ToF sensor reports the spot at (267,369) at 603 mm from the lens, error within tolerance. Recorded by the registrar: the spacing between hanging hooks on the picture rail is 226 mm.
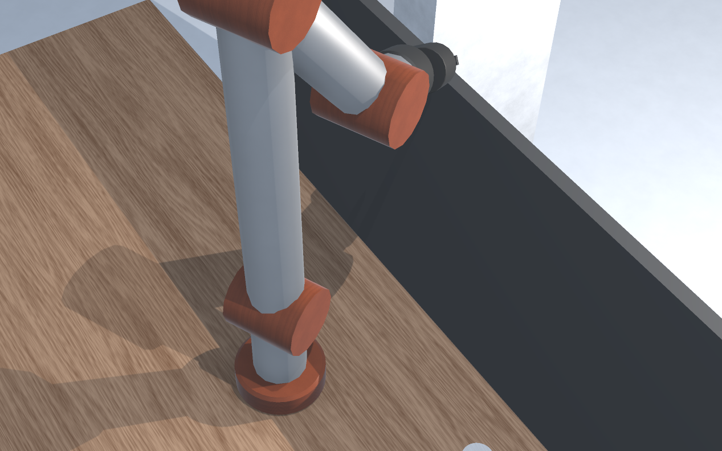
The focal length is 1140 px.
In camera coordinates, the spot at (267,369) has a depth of 603 mm.
